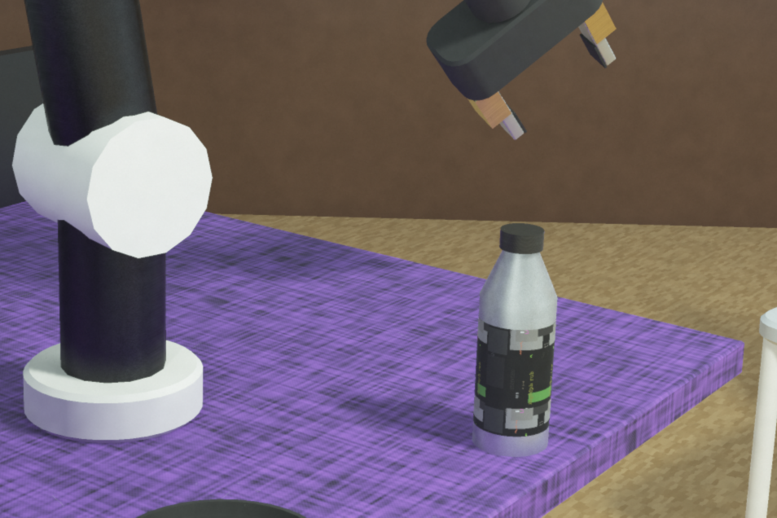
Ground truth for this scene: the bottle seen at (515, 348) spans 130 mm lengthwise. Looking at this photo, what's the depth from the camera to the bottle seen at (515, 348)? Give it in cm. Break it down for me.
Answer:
Real span: about 13.0 cm (given)
Edge pixels: (509, 456), (522, 223)
Span in pixels = sqrt((522 - 509)^2 + (456 - 223)^2) = 233 px
Focal length: about 1610 px
Distance from the camera = focal length * real span / span in pixels = 1610 * 13.0 / 233 = 89.8 cm
